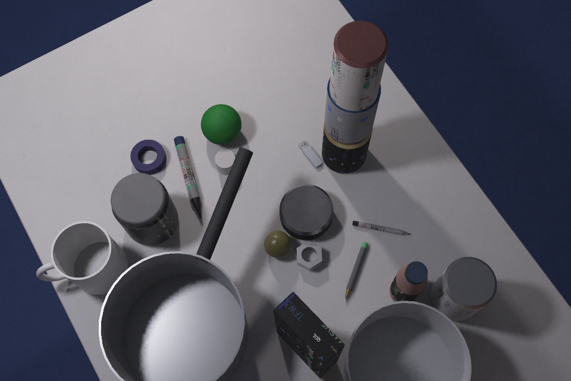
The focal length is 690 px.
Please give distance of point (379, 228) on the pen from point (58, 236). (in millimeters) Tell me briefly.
Around 488 mm.

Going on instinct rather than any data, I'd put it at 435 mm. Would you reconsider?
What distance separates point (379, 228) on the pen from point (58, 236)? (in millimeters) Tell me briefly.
Just about 488 mm.

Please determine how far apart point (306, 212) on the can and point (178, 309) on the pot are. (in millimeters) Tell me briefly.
That's roughly 248 mm.

